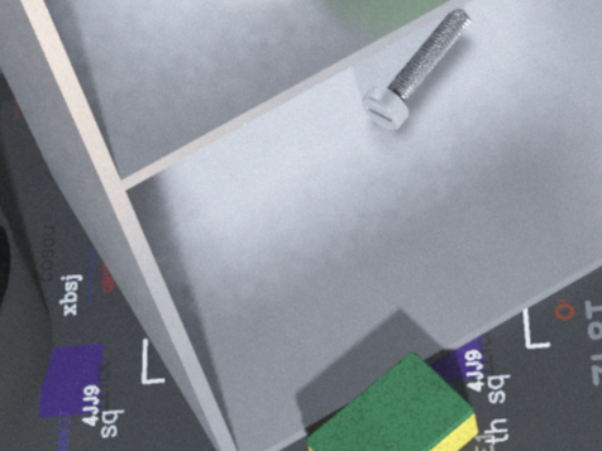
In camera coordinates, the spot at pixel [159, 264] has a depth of 1.35 meters.
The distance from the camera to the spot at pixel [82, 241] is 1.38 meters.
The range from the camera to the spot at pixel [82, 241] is 1.38 meters.
